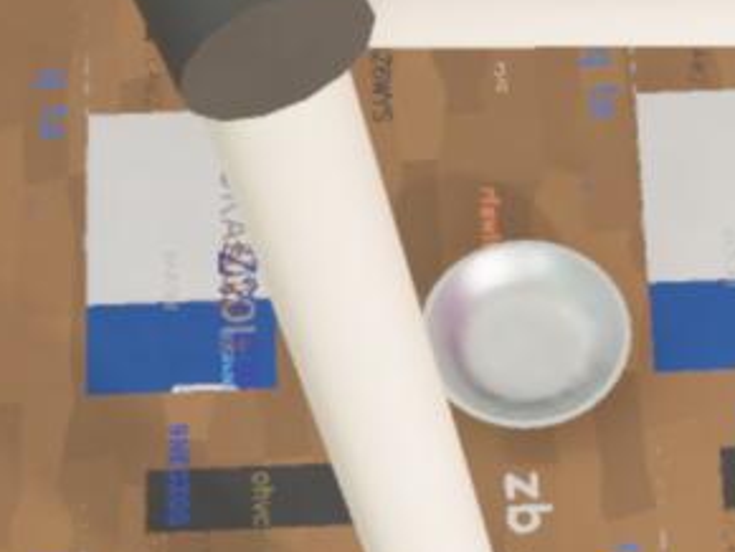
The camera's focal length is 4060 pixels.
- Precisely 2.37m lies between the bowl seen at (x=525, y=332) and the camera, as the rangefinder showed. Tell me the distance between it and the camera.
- It's 2.37m.
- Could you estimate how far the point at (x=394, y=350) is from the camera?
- Depth: 1.71m.
